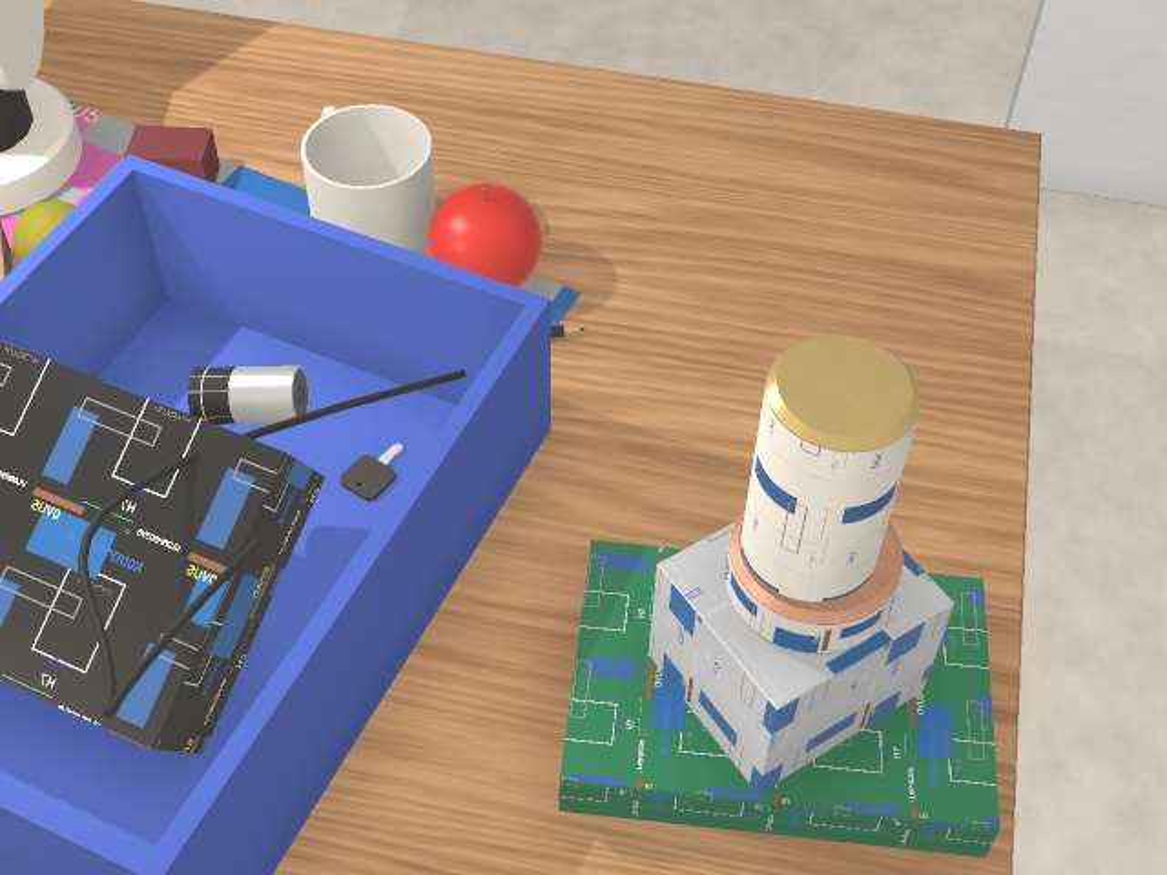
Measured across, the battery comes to 3 centimeters.
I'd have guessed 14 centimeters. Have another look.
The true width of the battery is 3 centimeters.
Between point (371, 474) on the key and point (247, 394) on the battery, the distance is 13 centimeters.
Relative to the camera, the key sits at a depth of 97 centimeters.
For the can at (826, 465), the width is 6 centimeters.
